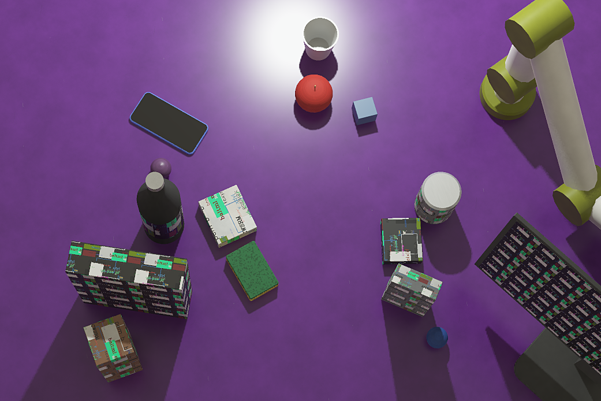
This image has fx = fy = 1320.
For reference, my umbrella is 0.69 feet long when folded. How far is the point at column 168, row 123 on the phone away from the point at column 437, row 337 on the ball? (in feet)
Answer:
2.1 feet
